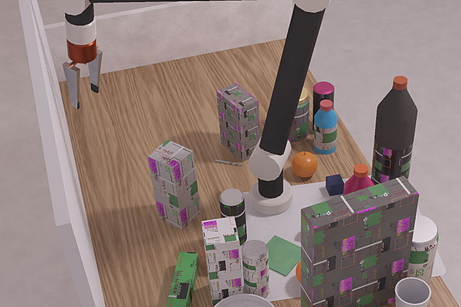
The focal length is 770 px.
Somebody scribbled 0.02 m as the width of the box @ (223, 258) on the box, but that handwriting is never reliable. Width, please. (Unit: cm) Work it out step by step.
Distance from the camera ≈ 148.5 cm
Edges: (207, 263), (240, 259)
Span in pixels = √((240 - 207)² + (263 - 259)²) = 33 px
True span = distance from the camera · span in pixels / focal length = 148.5 · 33 / 770 = 6.4 cm
